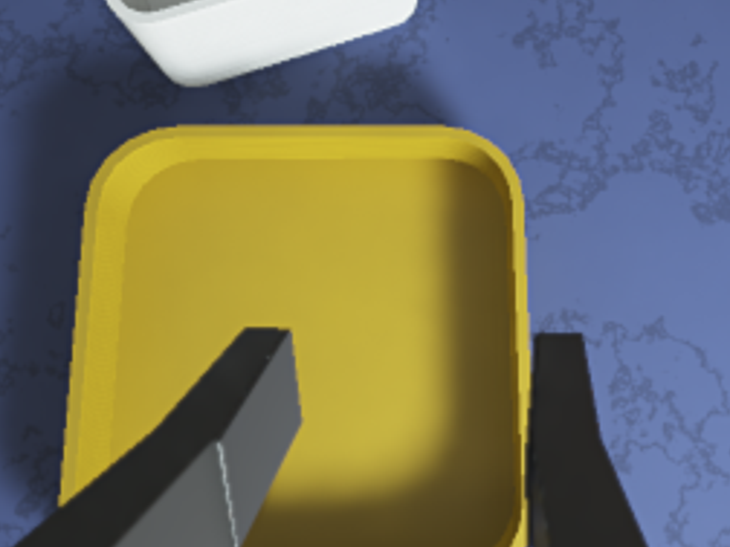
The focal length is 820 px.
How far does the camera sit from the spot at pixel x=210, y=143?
About 17 inches
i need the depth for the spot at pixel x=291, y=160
About 17.9 inches
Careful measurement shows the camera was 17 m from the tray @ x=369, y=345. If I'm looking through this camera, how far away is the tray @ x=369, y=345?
I think there's been a mix-up: it looks like 17.3 inches, not 17 m.
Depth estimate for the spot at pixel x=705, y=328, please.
About 16.8 inches
